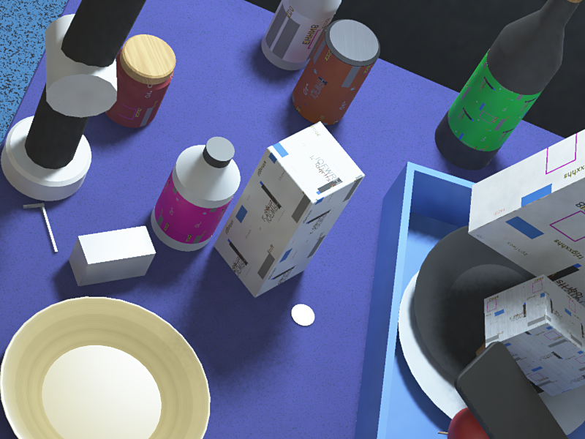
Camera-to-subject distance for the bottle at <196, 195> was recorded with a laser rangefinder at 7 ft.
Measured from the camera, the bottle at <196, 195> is 7 ft away.
